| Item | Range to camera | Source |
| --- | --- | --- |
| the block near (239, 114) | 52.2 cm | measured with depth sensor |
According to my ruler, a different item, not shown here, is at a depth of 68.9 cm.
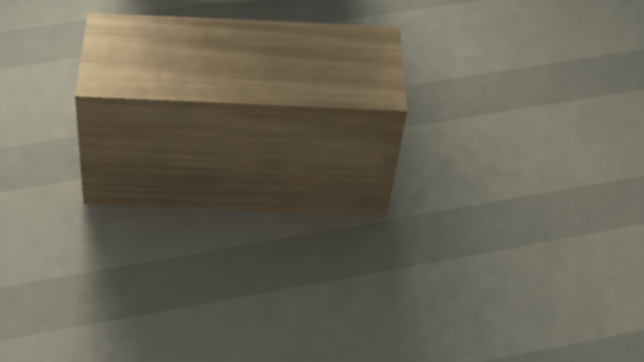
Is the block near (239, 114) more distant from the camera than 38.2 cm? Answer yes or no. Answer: yes
